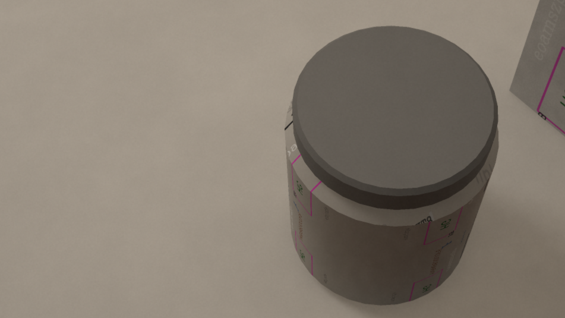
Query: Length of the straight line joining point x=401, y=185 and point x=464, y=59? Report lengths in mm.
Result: 65 millimetres
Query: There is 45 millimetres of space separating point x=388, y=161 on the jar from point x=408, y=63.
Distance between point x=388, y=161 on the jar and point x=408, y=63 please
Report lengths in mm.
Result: 45 millimetres
